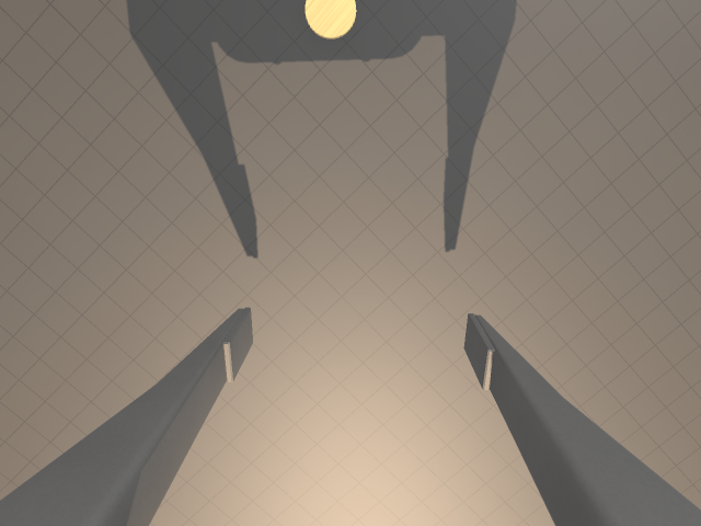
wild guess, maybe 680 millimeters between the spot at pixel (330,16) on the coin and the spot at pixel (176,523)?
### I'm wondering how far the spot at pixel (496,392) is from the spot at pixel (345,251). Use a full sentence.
Between the spot at pixel (345,251) and the spot at pixel (496,392), the distance is 92 millimeters.

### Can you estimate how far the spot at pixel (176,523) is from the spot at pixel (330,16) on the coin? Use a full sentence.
The vector from the spot at pixel (330,16) on the coin to the spot at pixel (176,523) has a length of 264 millimeters.

